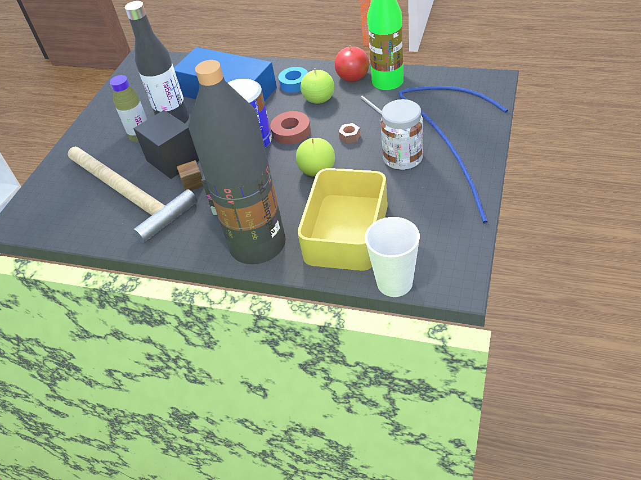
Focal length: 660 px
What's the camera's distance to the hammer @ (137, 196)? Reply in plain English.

Around 42.5 inches.

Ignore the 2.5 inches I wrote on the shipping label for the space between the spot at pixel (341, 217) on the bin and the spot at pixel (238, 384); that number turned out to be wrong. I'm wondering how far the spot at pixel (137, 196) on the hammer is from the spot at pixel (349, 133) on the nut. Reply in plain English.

It comes to 14.6 inches.

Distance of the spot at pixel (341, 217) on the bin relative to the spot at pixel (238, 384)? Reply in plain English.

About 16.3 inches, straight-line.

